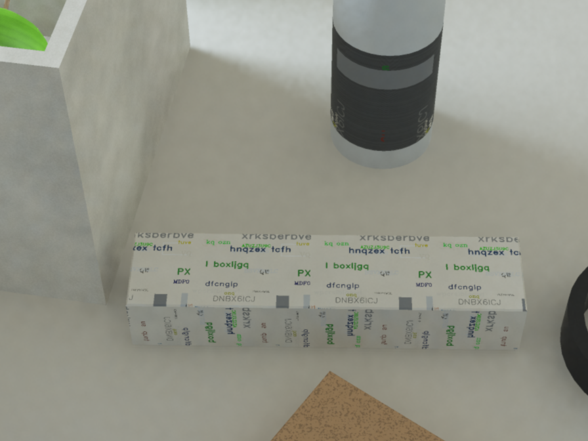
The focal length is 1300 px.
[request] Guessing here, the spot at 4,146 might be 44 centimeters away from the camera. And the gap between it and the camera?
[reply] It's roughly 59.4 centimeters from the lens.
